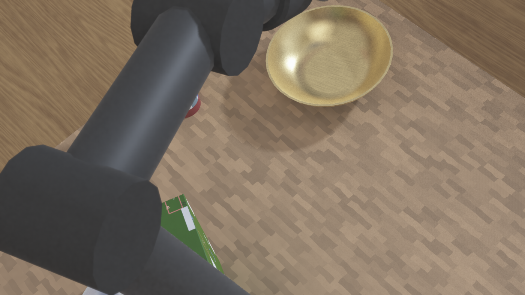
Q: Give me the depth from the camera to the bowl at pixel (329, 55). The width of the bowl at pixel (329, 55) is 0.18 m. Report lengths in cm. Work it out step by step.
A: Physical span ≈ 18.0 cm, as given
Edge pixels: (266, 67), (392, 44)
Span in pixels = sqrt((392 - 266)^2 + (67 - 44)^2) = 128 px
Focal length ≈ 850 px
Depth = focal length * physical span / span in pixels = 850 * 18.0 / 128 = 119.5 cm
